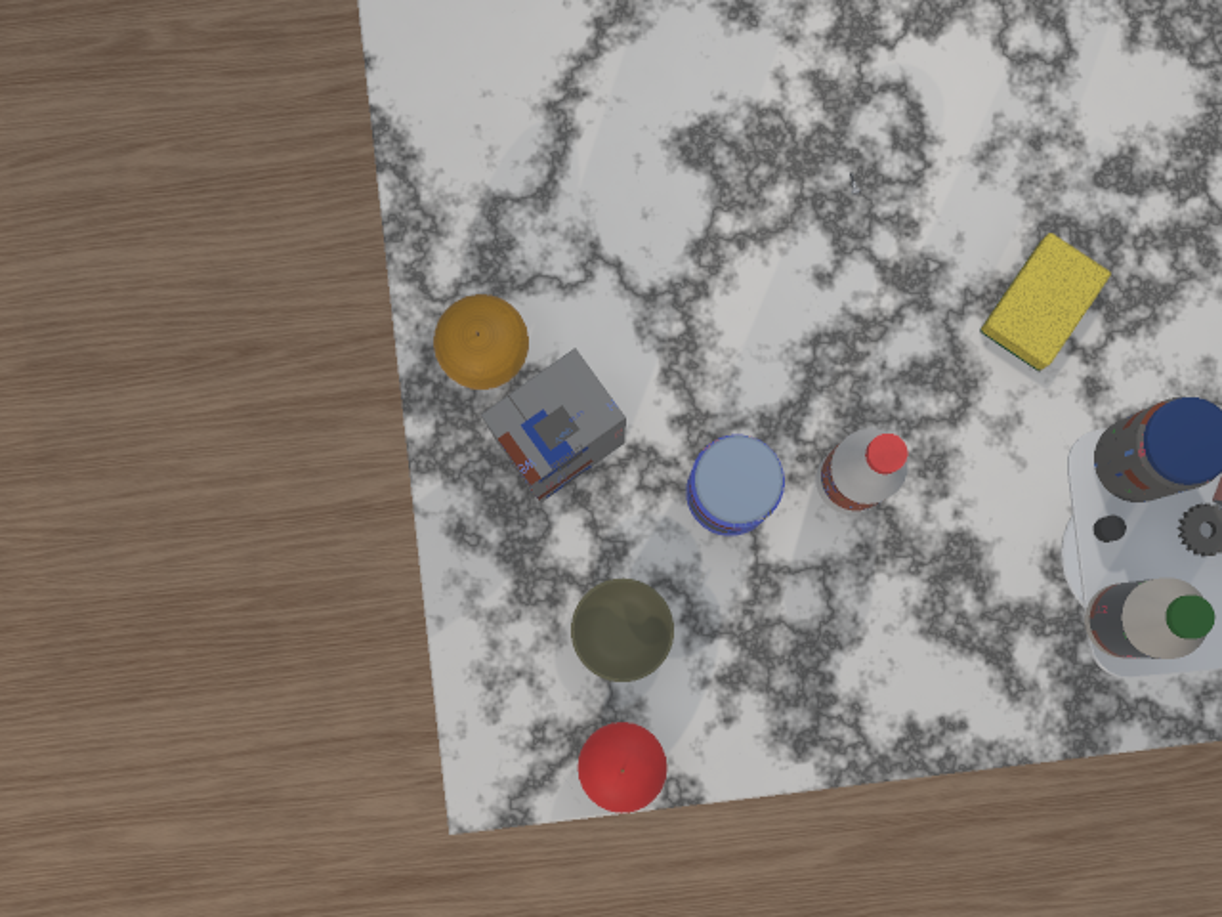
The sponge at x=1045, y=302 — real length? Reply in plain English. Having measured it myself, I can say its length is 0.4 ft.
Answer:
It's 0.4 ft.
